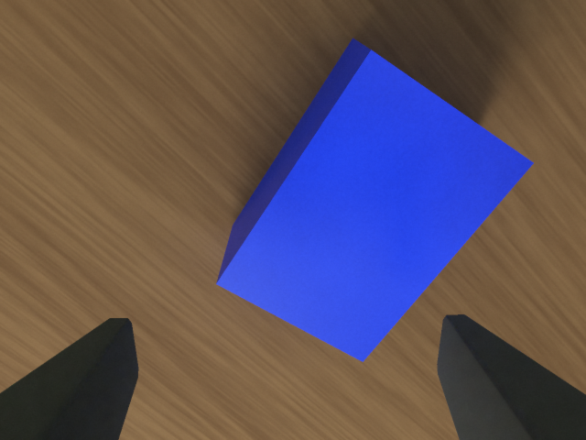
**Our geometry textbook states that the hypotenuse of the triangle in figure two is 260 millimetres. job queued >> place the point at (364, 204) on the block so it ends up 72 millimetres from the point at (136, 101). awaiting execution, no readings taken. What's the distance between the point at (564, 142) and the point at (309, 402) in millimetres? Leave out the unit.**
131

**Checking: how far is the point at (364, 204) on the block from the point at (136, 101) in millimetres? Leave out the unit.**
78

